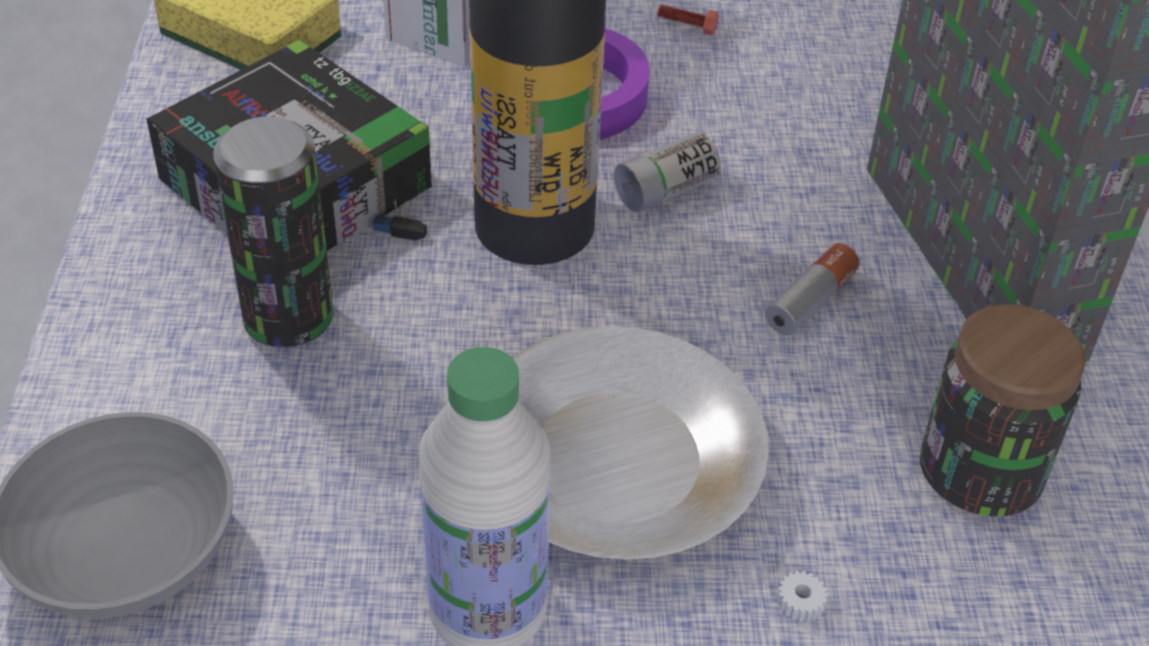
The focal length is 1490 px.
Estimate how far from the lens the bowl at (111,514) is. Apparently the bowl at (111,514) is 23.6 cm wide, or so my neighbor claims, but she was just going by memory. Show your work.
Real size ≈ 11.8 cm
Edge pixels: (0, 571), (224, 459)
Size in the image = √((224 − 0)² + (571 − 459)²) = 250 px
Distance from the camera = focal length × real size / size in the image = 1490 × 11.8 / 250 = 70.3 cm
